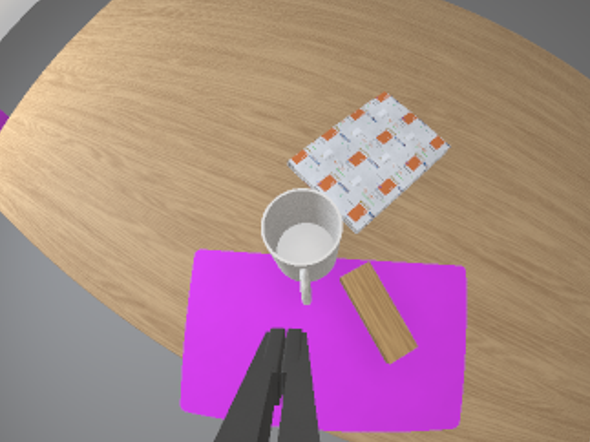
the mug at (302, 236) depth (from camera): 453 mm
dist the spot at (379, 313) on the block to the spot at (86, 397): 1273 mm
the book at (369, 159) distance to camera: 474 mm
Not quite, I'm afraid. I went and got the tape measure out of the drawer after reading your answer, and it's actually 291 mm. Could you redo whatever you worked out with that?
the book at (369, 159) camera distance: 291 mm
